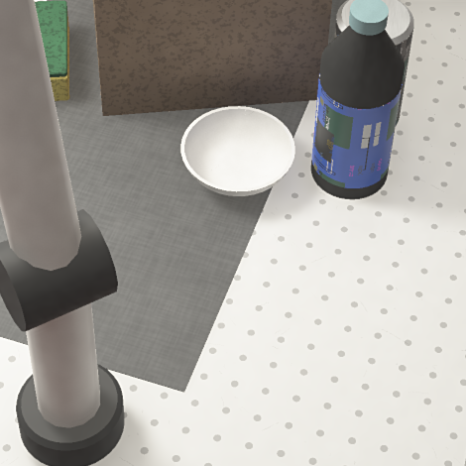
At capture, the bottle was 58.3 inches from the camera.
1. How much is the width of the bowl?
5.1 inches
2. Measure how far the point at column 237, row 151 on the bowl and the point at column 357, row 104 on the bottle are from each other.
8.1 inches
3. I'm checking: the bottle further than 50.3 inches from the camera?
yes
